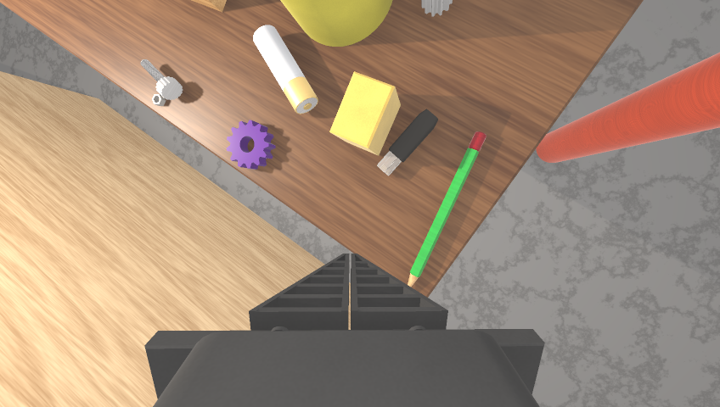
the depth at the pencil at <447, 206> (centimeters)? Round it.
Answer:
21 centimetres
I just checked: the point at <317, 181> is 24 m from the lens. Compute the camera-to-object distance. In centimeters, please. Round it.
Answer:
It looks closer to 24 centimetres, so I'd double-check that 24 m.
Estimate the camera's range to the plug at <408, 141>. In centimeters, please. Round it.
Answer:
21 centimetres
